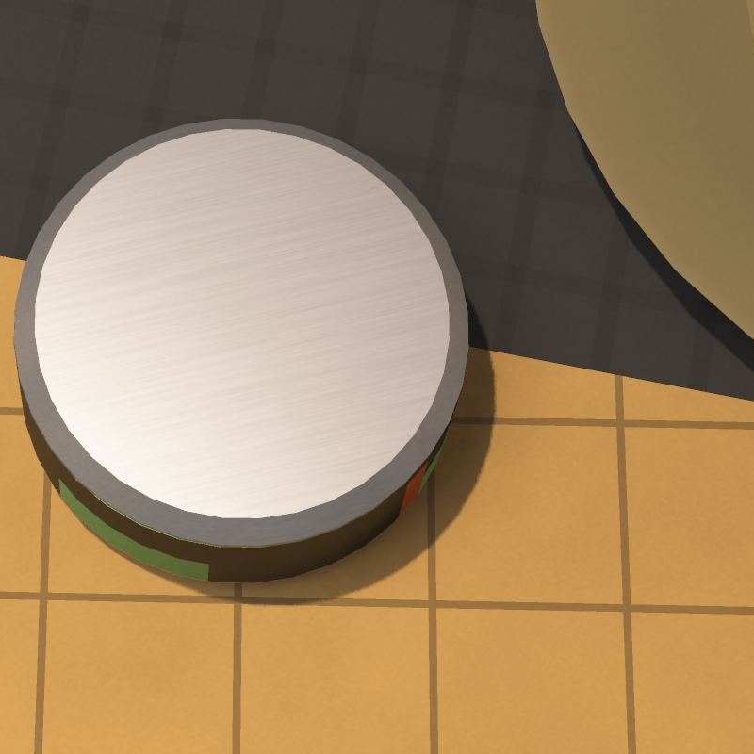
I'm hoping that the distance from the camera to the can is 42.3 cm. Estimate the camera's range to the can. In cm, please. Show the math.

Physical size ≈ 8.4 cm
Opposite edges: (15, 351), (467, 351)
Apparent size = 467 - 15 = 452 px
Focal length ≈ 2780 px
Distance from the camera = focal length * physical size / apparent size = 2780 * 8.4 / 452 = 51.7 cm
